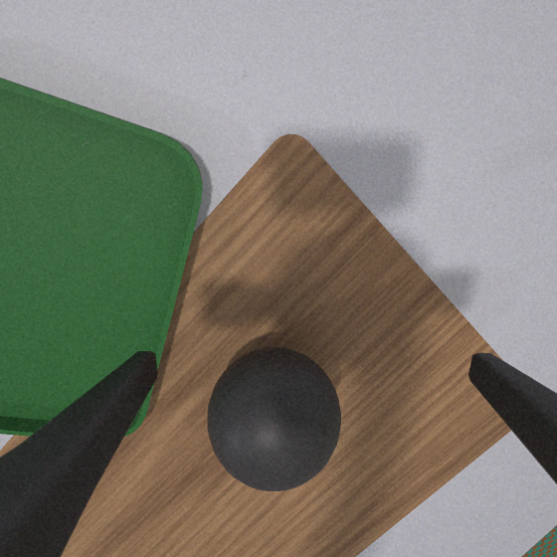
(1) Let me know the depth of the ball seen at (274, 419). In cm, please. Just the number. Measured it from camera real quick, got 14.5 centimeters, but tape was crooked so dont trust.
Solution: 14.3
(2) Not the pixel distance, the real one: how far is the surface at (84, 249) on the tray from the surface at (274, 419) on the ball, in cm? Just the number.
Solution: 11.2
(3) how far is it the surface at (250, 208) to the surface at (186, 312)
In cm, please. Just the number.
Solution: 6.4
